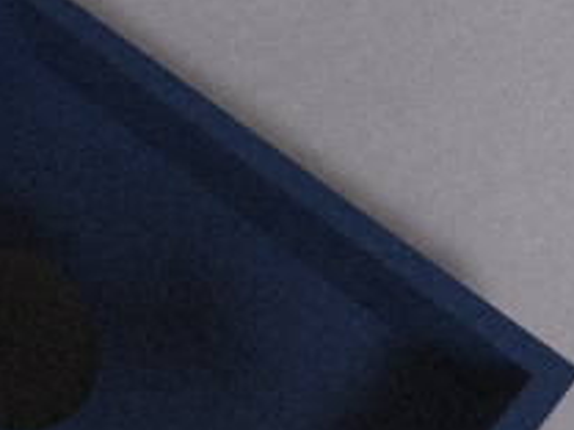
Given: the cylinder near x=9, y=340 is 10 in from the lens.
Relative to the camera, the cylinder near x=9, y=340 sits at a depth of 10 in.
